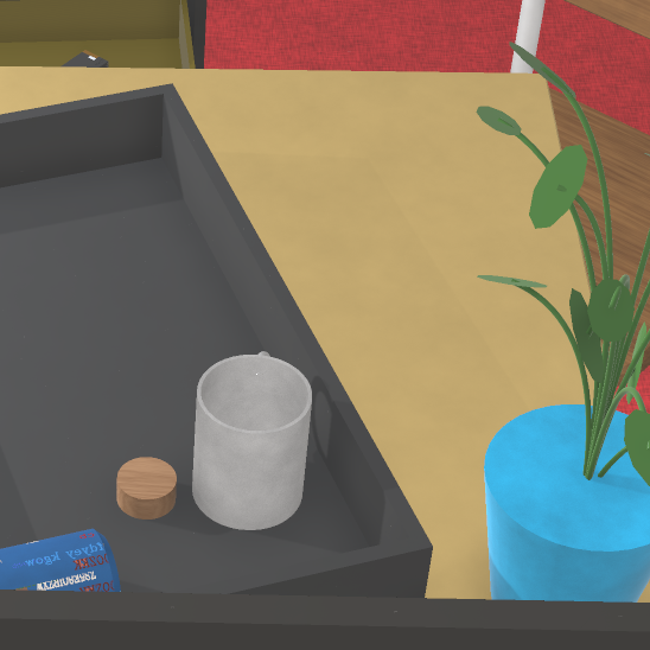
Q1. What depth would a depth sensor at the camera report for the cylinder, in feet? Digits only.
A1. 5.6

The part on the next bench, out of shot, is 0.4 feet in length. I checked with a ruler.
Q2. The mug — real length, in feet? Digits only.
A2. 0.4

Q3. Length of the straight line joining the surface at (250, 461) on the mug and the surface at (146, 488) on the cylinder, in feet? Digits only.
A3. 0.3

